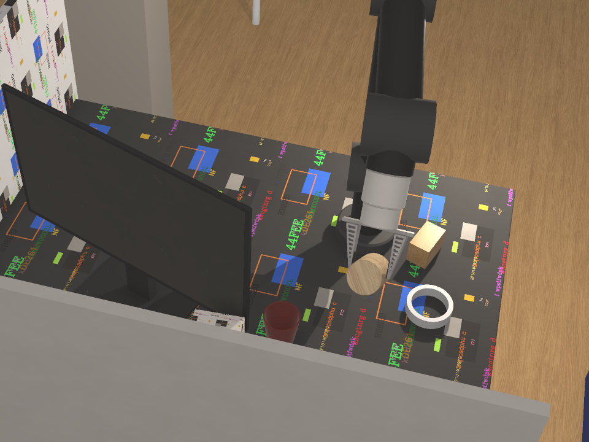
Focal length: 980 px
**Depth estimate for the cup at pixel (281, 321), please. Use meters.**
It's about 1.93 m away.

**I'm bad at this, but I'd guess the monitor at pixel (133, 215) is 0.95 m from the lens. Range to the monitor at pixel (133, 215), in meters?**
It's roughly 1.78 m from the lens.

